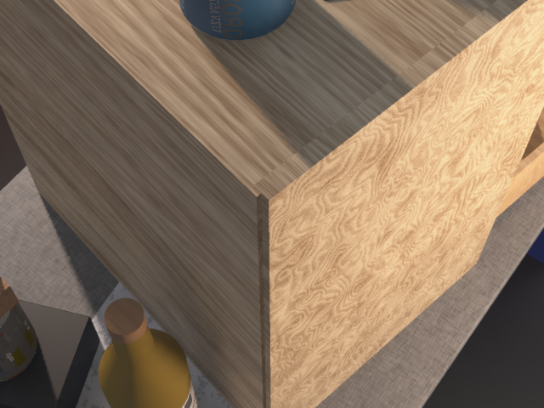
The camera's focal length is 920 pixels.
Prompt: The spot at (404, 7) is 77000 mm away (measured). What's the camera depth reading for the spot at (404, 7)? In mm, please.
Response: It looks closer to 581 mm, so I'd double-check that 77000 mm.

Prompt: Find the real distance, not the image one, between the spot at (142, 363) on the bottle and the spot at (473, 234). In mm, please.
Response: 377 mm.

